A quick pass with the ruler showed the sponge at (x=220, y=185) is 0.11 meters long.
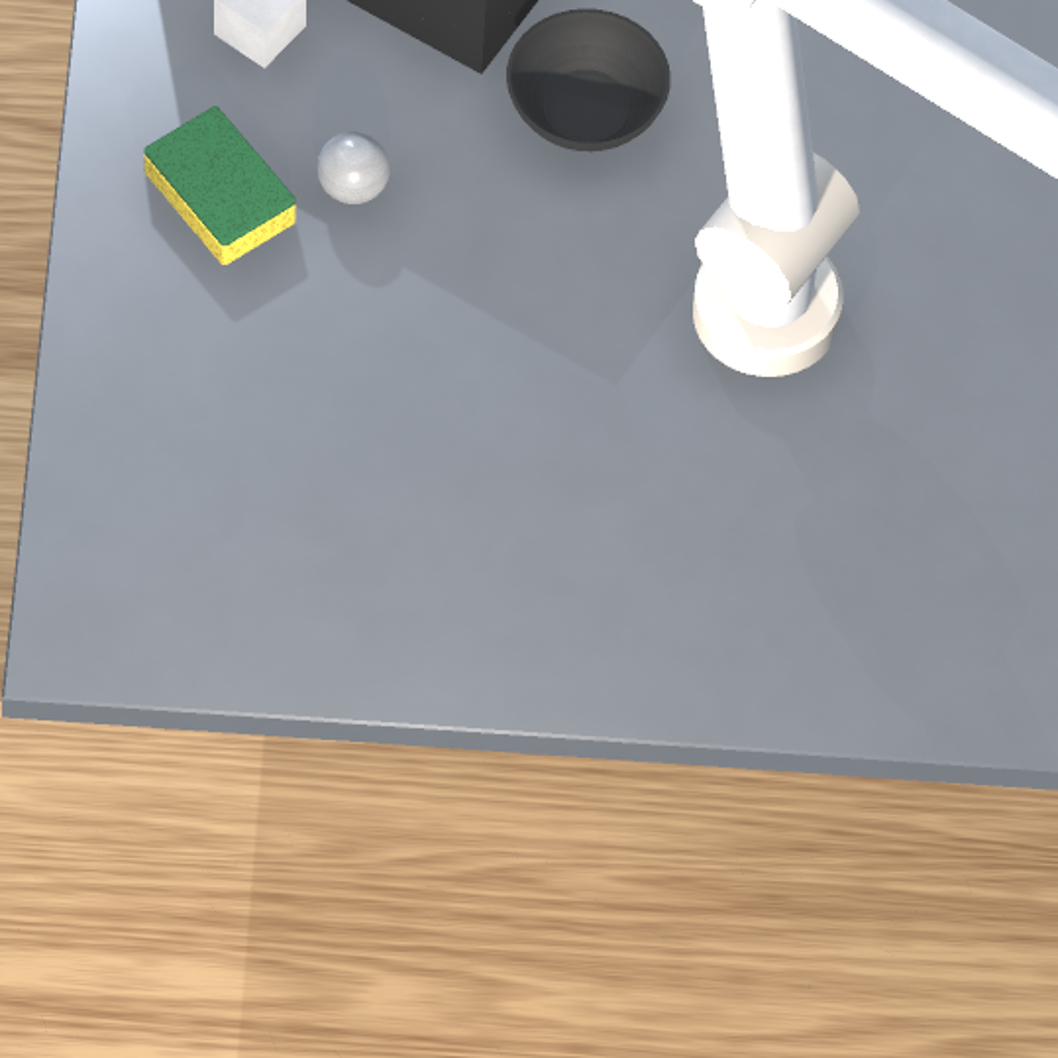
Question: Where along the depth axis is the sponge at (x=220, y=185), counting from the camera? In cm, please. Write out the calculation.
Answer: Physical size = 11.0 cm (as stated)
Edges: (173, 129), (266, 241)
Size in the image = √((266 − 173)² + (241 − 129)²) = 146 px
Focal length ≈ 7250 px
Distance from the camera = focal length × physical size ÷ size in the image = 7250 × 11.0 ÷ 146 = 546.2 cm
